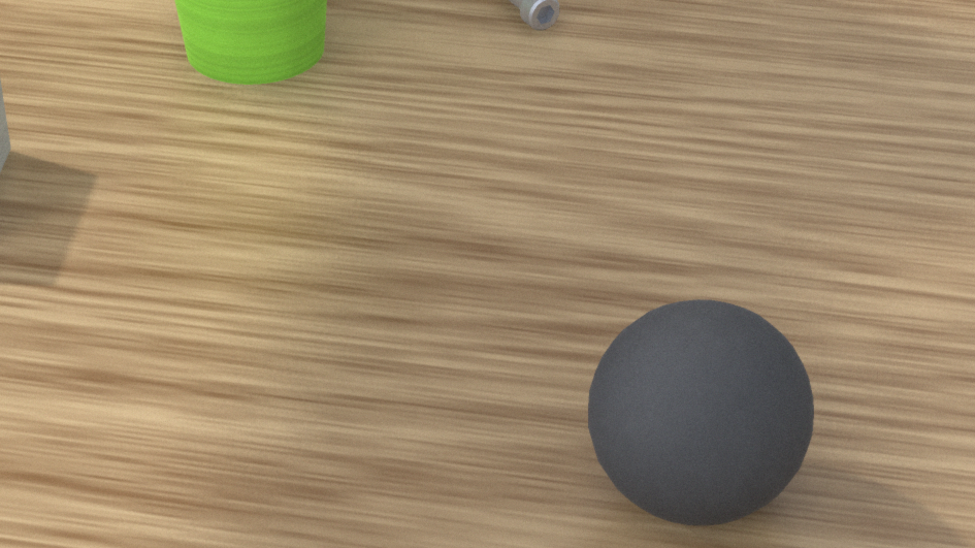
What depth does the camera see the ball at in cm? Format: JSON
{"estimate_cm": 59.9}

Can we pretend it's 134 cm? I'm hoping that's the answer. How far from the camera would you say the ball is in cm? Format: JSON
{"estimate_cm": 59.9}

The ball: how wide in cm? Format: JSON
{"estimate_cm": 5.5}

